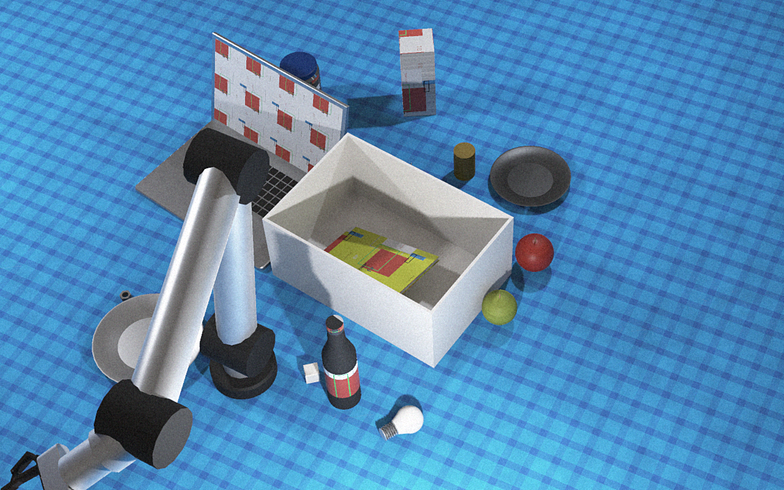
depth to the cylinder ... 2.64 m
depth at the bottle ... 2.26 m
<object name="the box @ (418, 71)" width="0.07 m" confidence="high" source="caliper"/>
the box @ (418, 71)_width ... 0.07 m
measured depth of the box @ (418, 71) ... 2.79 m
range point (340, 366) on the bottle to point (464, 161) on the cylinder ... 0.6 m
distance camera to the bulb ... 2.38 m
